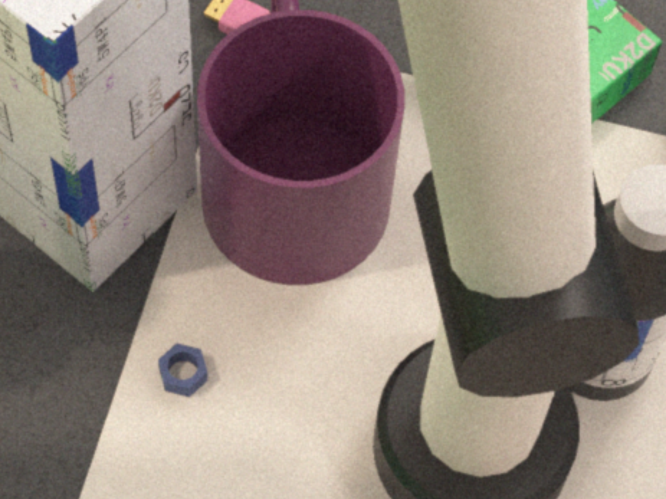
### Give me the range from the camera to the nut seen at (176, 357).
Around 83 centimetres.

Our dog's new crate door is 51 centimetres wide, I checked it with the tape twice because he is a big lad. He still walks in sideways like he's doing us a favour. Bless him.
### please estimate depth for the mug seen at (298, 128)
It's 88.7 centimetres away.

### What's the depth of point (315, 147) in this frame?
Close to 88.3 centimetres.

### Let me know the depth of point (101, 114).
I'd say 74 centimetres.

